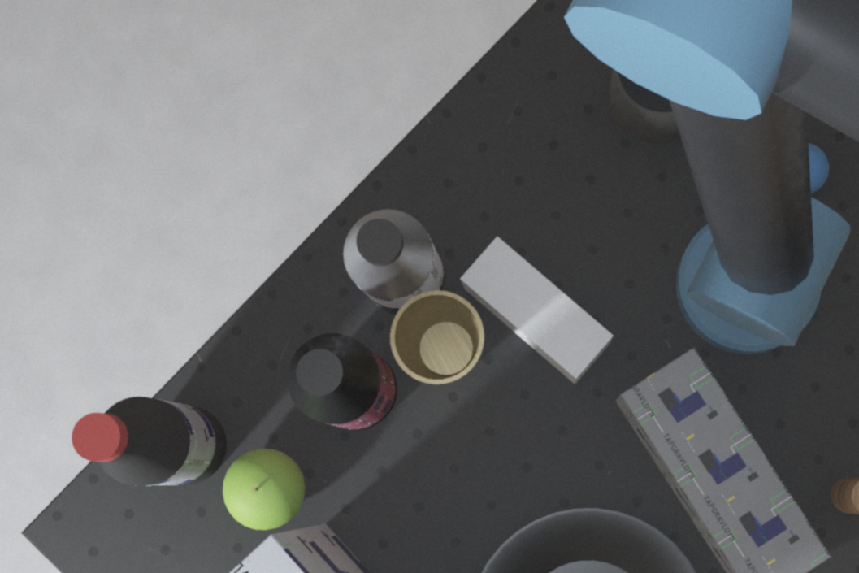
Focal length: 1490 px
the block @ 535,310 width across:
4.4 cm
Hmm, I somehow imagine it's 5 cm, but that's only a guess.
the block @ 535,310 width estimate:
4.4 cm
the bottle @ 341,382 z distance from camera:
96.2 cm
